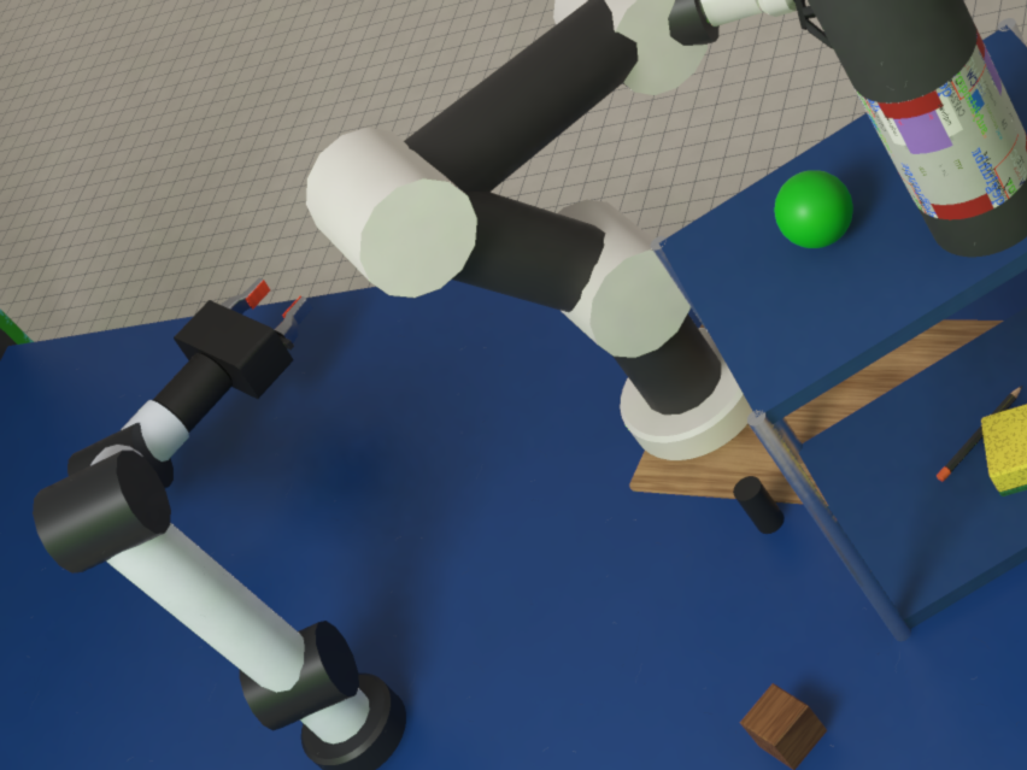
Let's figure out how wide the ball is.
~0.2 feet.
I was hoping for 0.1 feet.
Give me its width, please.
~0.2 feet.
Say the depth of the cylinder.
~5.7 feet.
